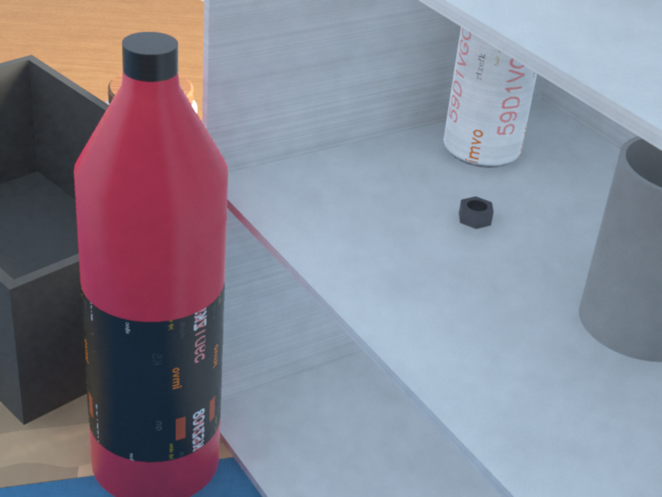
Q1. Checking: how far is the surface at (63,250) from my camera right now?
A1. About 95.5 centimetres

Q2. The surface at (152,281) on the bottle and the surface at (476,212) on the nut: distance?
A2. About 19.7 centimetres

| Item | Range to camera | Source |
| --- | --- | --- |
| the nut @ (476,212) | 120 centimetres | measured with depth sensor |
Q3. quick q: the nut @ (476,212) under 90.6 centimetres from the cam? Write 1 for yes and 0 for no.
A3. 0

